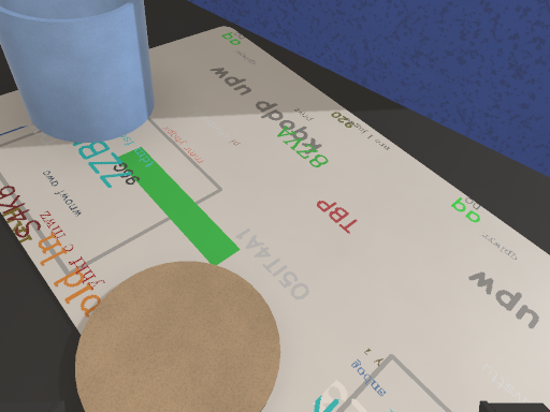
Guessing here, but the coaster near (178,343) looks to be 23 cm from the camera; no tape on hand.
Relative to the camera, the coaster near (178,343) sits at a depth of 20 cm.
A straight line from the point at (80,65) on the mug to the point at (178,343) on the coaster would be 16 cm long.
